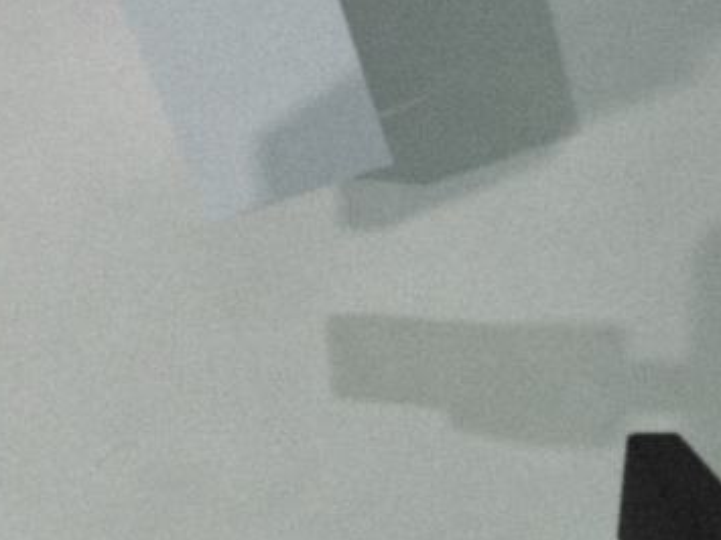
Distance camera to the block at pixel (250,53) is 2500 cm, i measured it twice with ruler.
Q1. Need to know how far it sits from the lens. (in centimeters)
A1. That 2500 cm doesn't fit this picture. I'd estimate 12.6 cm.

